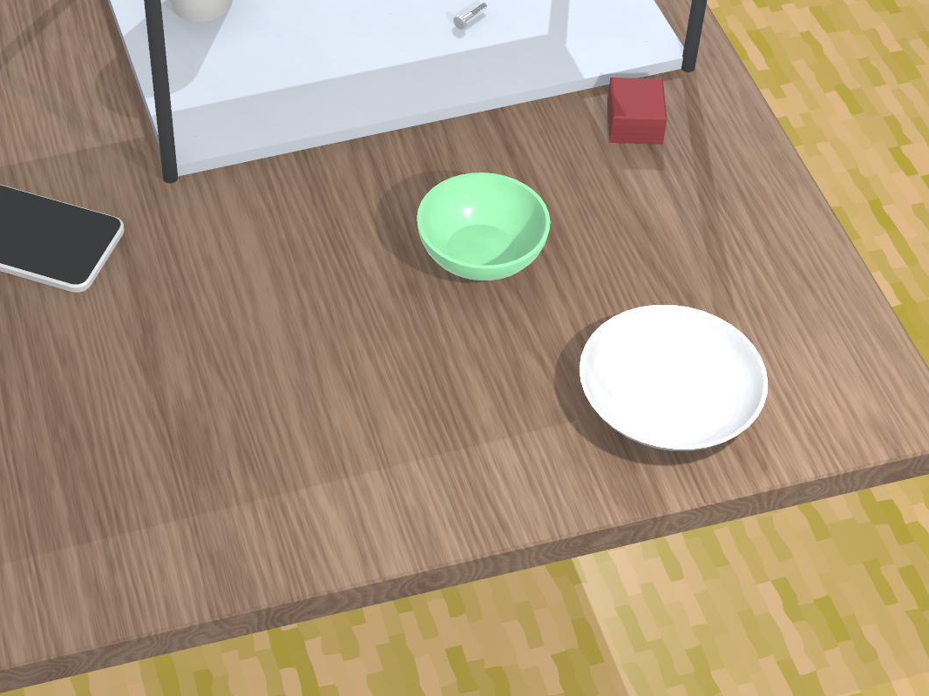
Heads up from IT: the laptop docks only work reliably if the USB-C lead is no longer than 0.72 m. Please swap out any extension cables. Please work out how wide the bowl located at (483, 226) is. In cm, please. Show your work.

Depth ≈ 142.9 cm
Edge pixels: (417, 226), (549, 226)
Size in the image = 549 − 417 = 132 px
Focal length ≈ 1930 px
Actual size = depth × size in the image ÷ focal length = 142.9 × 132 ÷ 1930 = 9.8 cm
